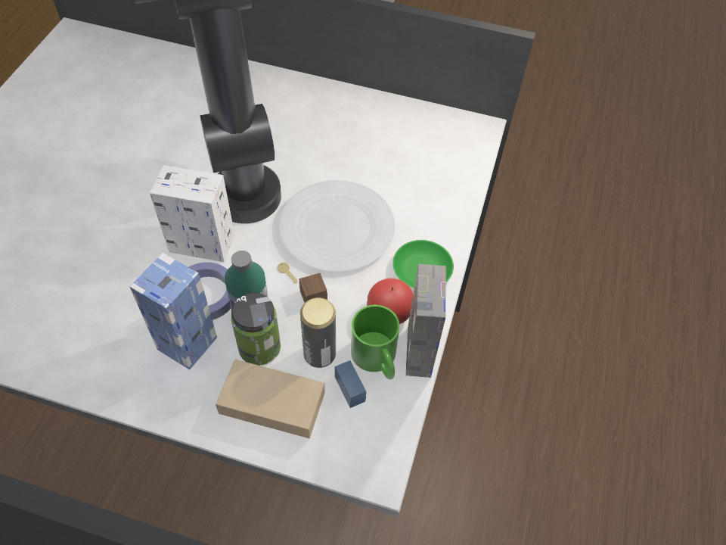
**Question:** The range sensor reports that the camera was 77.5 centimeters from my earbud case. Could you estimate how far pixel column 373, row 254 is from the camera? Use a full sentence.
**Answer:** Relative to the camera, pixel column 373, row 254 sits at a depth of 124.8 centimeters.

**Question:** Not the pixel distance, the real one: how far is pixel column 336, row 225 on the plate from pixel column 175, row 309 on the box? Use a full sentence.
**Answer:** A straight line from pixel column 336, row 225 on the plate to pixel column 175, row 309 on the box would be 39.6 centimeters long.

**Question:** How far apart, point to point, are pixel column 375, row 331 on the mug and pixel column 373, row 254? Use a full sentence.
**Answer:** Measured point to point, pixel column 375, row 331 on the mug and pixel column 373, row 254 are 15.3 centimeters apart.

